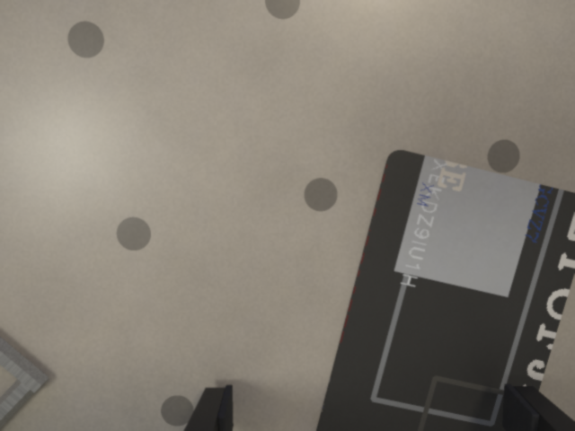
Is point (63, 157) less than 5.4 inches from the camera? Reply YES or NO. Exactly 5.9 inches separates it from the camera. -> NO
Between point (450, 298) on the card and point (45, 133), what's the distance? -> 5.1 inches
